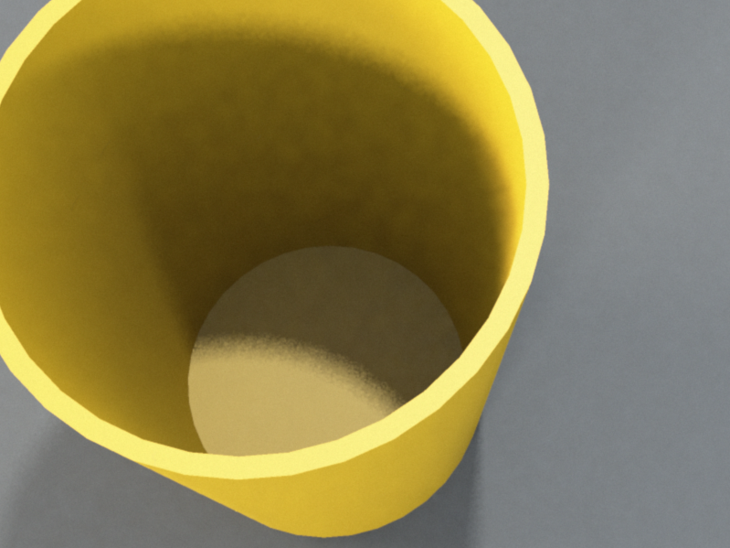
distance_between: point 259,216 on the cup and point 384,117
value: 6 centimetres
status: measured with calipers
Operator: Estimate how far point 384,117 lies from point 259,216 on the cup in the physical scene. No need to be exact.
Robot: 6 centimetres.
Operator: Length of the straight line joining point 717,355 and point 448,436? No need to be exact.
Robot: 11 centimetres.
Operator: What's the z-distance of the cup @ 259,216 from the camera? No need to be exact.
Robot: 50 centimetres.
